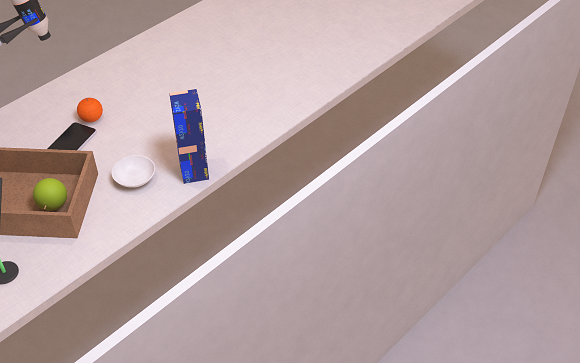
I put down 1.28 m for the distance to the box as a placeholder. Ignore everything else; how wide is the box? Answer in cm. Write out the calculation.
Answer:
Distance from the camera ≈ 169.8 cm
Edge pixels: (175, 138), (204, 134)
Apparent size = √((204 − 175)² + (138 − 134)²) = 29 px
Focal length ≈ 770 px
Actual size = distance from the camera × apparent size ÷ focal length = 169.8 × 29 ÷ 770 = 6.4 cm
